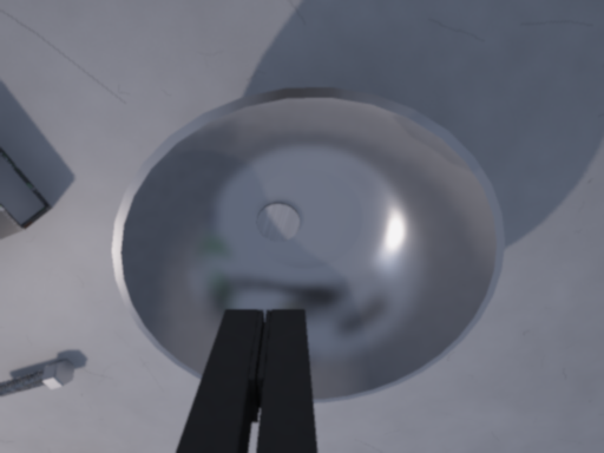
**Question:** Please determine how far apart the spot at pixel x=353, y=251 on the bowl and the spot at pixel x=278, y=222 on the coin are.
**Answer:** 4.5 cm

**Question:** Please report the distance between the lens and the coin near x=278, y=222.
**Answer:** 18.6 cm

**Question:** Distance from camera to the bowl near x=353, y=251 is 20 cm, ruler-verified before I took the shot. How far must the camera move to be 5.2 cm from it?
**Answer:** 14.8 cm

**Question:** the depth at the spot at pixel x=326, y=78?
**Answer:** 15.8 cm

